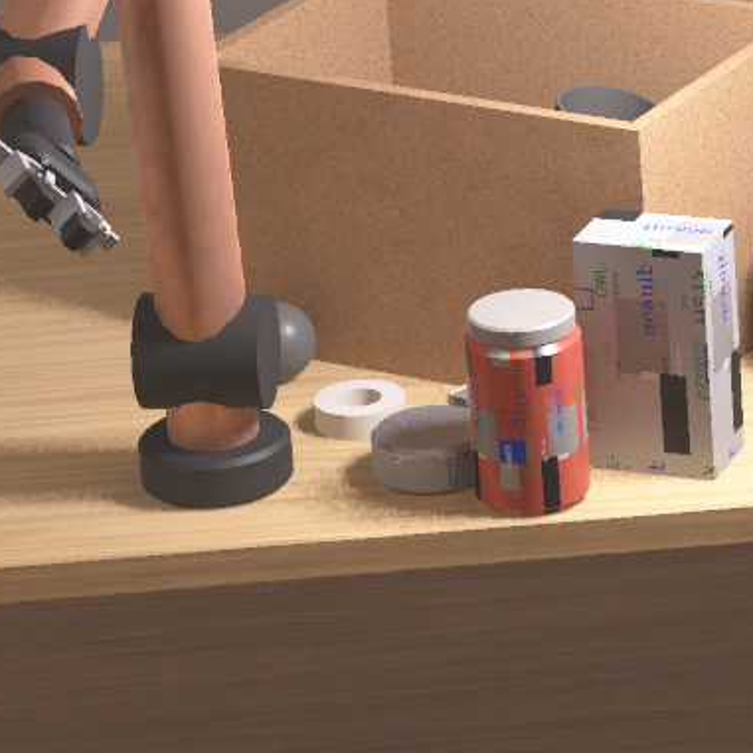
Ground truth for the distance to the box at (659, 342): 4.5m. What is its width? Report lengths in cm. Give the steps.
Distance from the camera ≈ 450.0 cm (as stated)
Edges: (583, 348), (737, 340)
Apparent size = √((737 - 583)² + (348 - 340)²) = 154 px
Focal length ≈ 5980 px
Real size = distance from the camera · apparent size / focal length = 450.0 · 154 / 5980 = 11.6 cm
